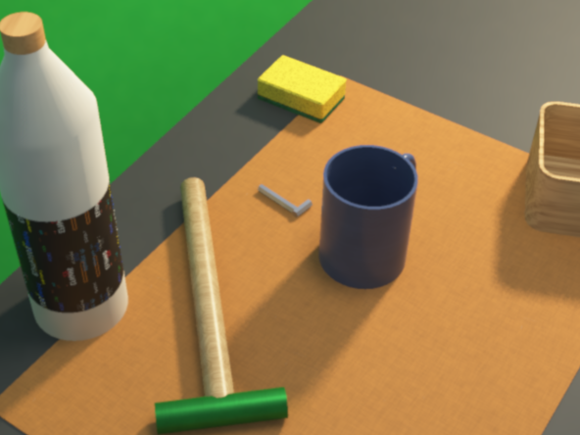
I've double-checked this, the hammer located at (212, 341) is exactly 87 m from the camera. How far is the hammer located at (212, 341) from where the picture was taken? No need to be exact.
87 m can't be right. It looks like about 0.84 m.
